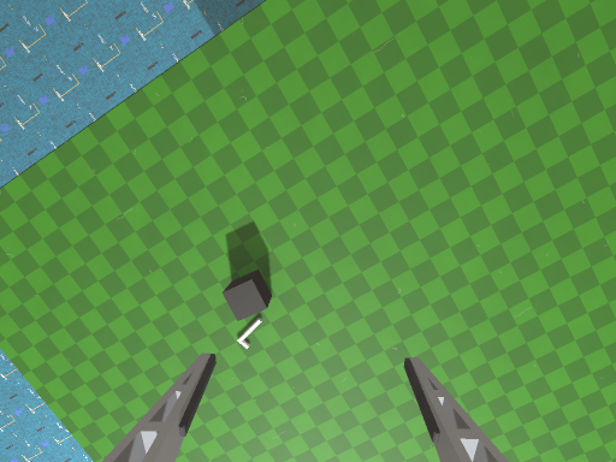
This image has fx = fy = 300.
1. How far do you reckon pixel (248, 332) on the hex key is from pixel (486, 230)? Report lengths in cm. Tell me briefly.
Looks like 25.3 cm.
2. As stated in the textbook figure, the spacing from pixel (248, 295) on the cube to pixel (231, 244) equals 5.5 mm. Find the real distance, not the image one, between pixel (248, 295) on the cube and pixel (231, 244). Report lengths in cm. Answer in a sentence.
It looks closer to 5.5 cm, so I'd double-check that 5.5 mm.
